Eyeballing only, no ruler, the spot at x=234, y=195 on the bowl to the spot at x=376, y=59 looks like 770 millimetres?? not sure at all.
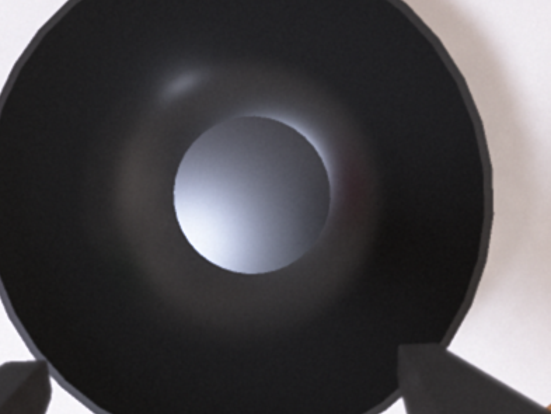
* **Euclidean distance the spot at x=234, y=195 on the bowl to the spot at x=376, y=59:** 88 millimetres
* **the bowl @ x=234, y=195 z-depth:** 268 millimetres
